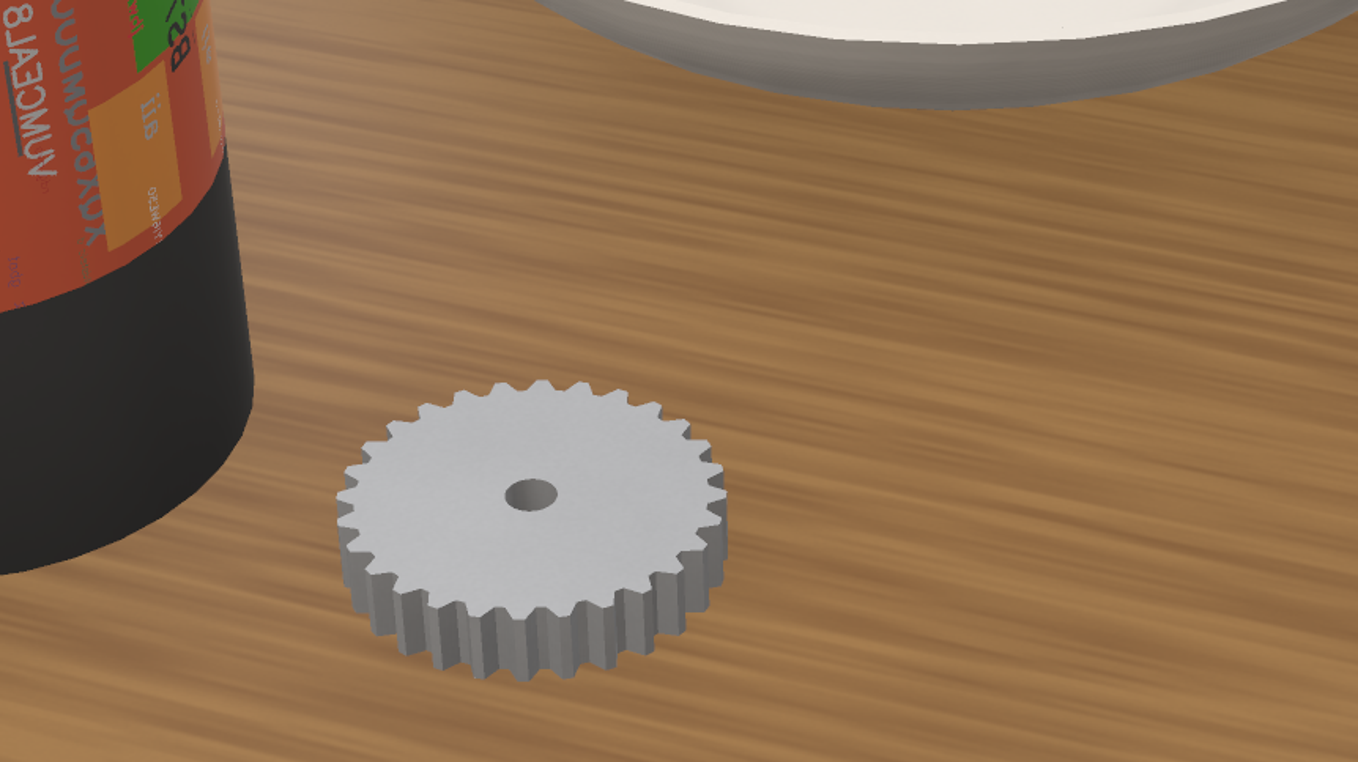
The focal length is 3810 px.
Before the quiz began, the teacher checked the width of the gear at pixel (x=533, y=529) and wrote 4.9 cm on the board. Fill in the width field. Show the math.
Physical size = 4.9 cm (as stated)
There's nothing to calculate: the width is 4.9 cm.
